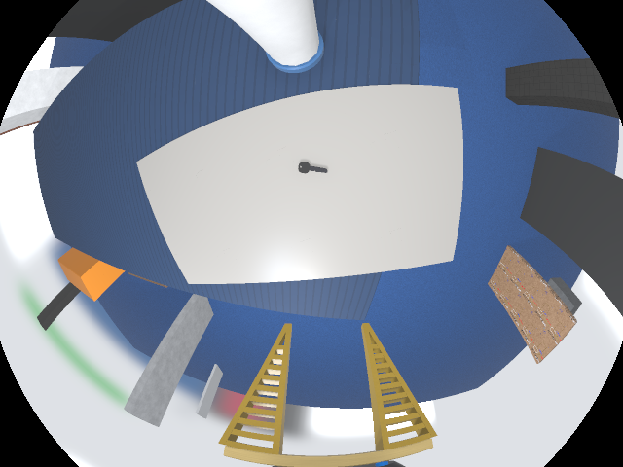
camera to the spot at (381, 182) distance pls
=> Roughly 33 cm
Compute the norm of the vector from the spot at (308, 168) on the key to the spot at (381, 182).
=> Roughly 12 cm
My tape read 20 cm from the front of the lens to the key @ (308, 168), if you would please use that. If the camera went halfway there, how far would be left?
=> 10 cm
